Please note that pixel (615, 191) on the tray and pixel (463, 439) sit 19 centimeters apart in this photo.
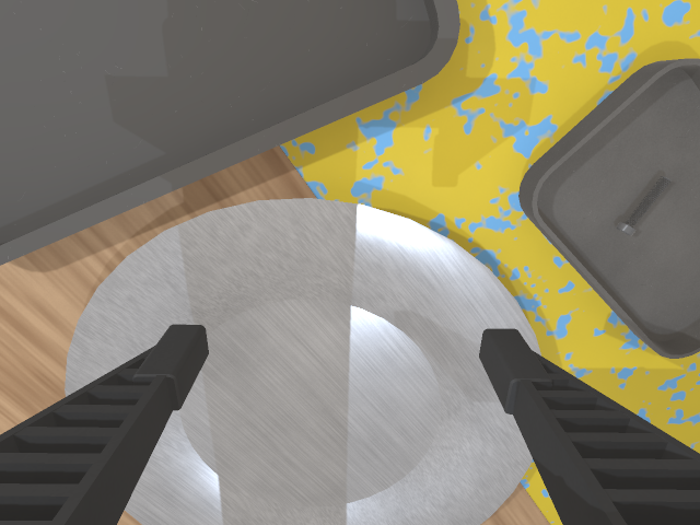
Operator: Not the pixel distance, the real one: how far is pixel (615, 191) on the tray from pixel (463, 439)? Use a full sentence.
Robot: The straight-line distance between pixel (615, 191) on the tray and pixel (463, 439) is 19 centimeters.
